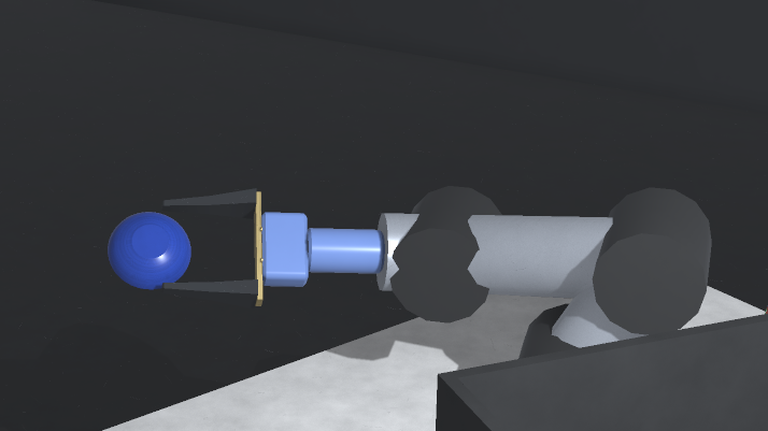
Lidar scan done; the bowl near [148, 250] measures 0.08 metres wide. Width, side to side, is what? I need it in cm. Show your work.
Real size ≈ 8.0 cm (as stated)
So the width is 8.0 cm.
